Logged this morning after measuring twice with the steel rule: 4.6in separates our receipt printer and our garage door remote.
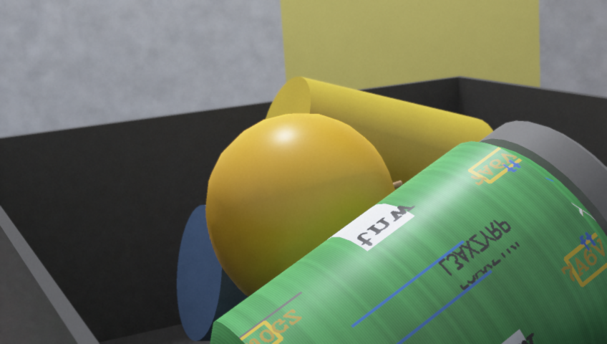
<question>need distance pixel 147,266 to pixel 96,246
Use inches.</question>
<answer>1.2in.</answer>
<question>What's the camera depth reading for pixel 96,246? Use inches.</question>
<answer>20.2in.</answer>
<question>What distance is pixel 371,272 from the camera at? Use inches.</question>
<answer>11in.</answer>
